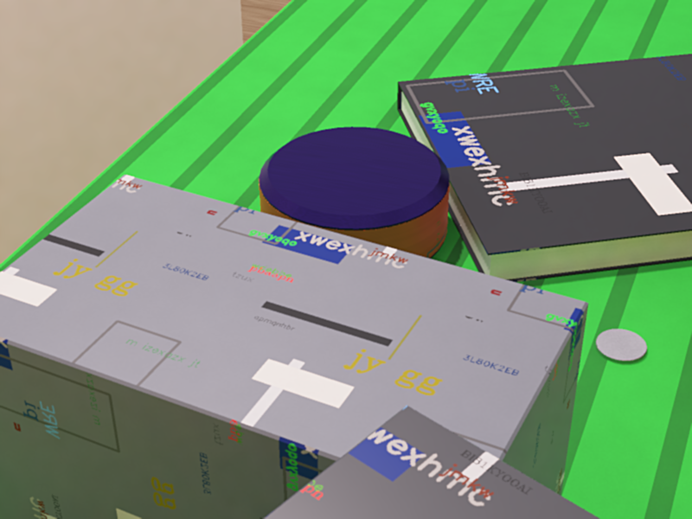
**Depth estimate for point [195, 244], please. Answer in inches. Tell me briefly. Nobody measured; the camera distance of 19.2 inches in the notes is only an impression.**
Looks like 14.7 inches.

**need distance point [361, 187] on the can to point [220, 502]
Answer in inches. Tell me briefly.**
About 8.3 inches apart.

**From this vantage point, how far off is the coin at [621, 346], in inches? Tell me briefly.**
The depth is 18.6 inches.

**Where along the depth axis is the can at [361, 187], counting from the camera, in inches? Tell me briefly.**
20 inches or so.

